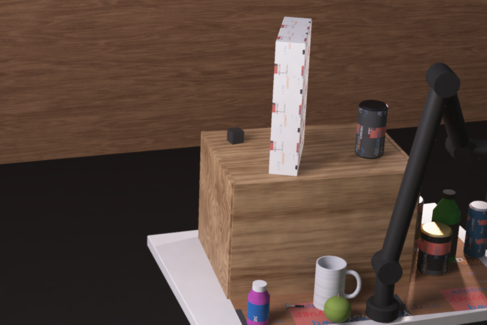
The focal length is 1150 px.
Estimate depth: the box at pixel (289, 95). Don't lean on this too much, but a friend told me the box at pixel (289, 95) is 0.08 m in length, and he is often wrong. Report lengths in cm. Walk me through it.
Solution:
Actual size ≈ 34.9 cm
Edges: (284, 174), (294, 17)
Size in pixels = √((294 - 284)² + (174 - 17)²) = 157 px
Depth = focal length · actual size / size in pixels = 1150 · 34.9 / 157 = 255.6 cm
